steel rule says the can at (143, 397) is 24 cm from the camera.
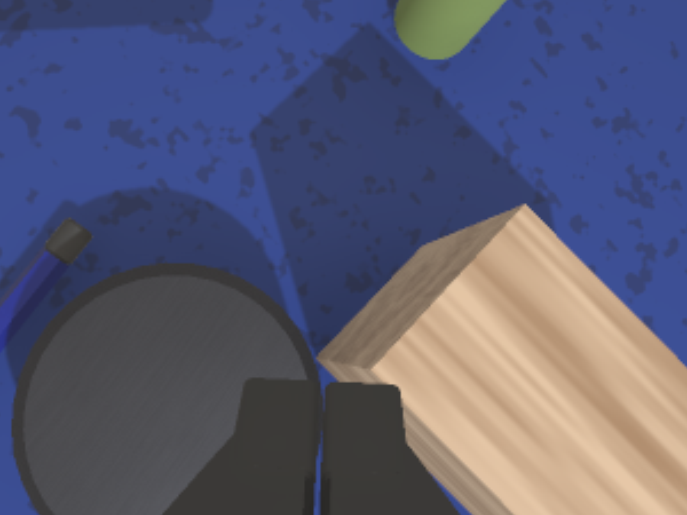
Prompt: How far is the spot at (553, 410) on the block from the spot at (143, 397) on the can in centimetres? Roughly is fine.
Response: 13 cm.

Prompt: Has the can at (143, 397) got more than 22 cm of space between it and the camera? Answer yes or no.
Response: Yes.

